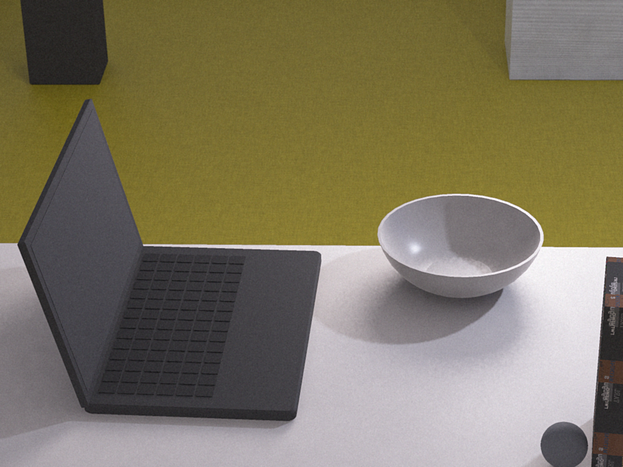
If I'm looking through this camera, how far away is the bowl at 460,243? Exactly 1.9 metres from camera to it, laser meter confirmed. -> The stated value is 1.9 metres.
